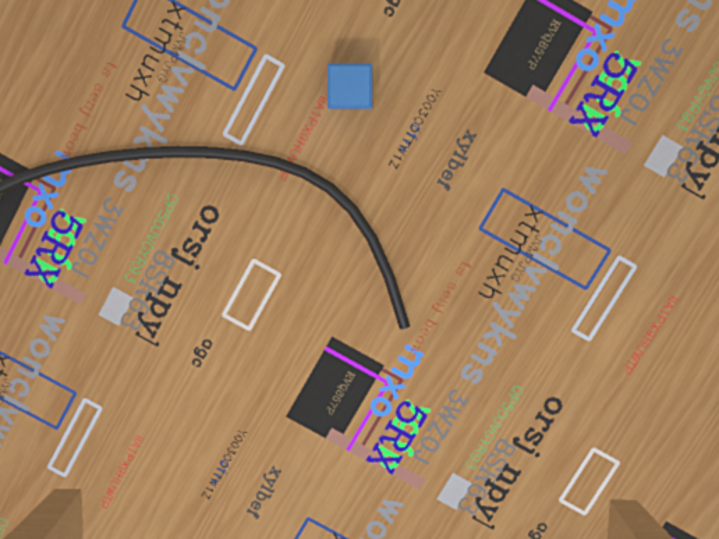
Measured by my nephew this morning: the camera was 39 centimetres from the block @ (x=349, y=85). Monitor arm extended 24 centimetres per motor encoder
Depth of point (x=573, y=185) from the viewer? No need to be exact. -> roughly 42 centimetres
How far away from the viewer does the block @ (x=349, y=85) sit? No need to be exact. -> 39 centimetres
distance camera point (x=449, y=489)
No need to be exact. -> roughly 45 centimetres
